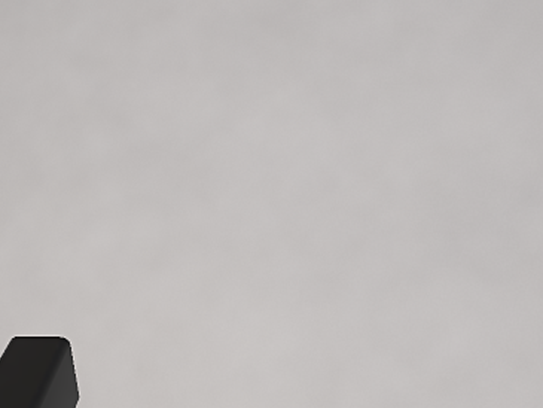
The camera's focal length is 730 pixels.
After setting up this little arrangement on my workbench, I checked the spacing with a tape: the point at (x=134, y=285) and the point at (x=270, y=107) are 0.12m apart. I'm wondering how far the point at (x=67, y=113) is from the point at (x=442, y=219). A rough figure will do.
0.24m
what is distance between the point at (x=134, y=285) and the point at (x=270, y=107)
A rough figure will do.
0.12m
